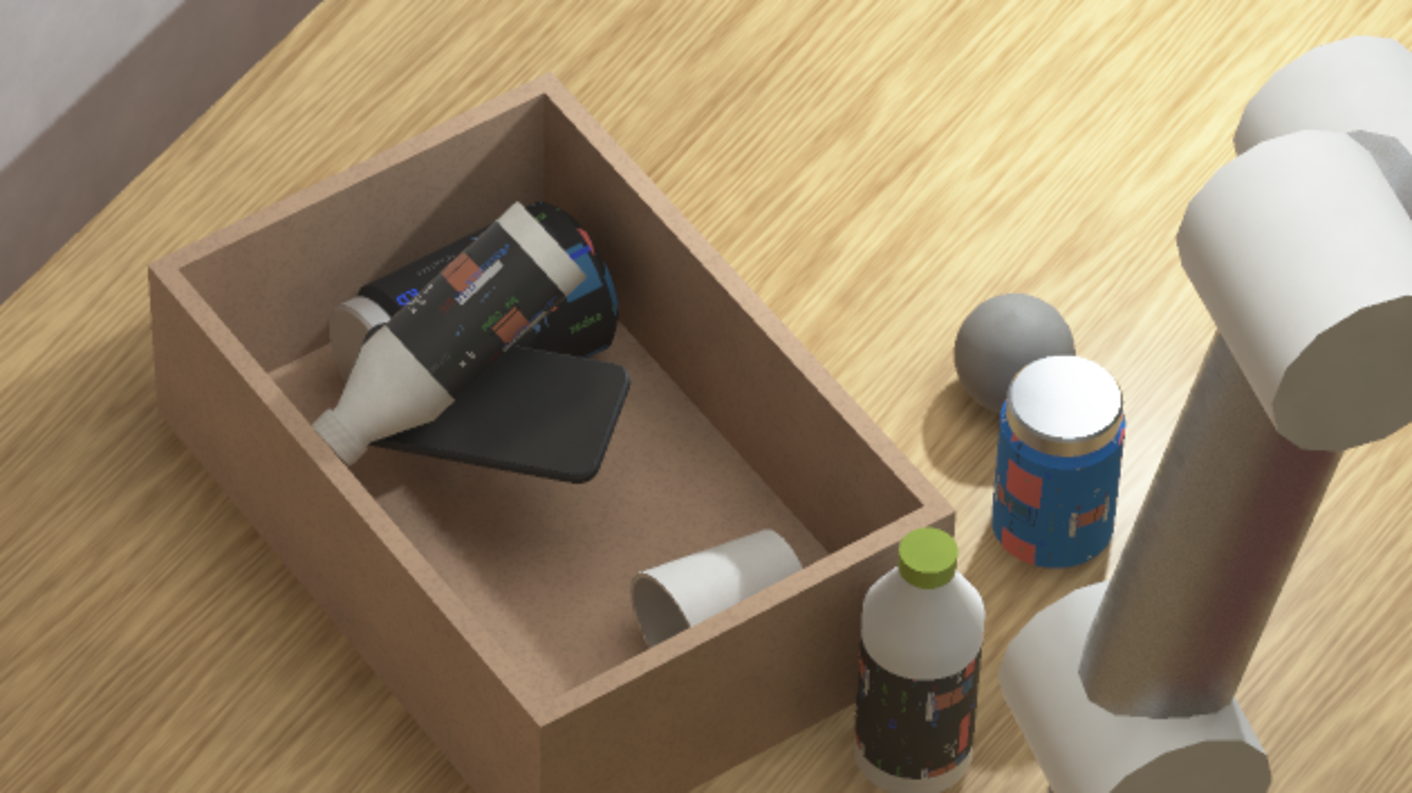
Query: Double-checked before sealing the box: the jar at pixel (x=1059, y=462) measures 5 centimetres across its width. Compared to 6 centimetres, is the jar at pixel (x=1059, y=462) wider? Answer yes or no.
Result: No.
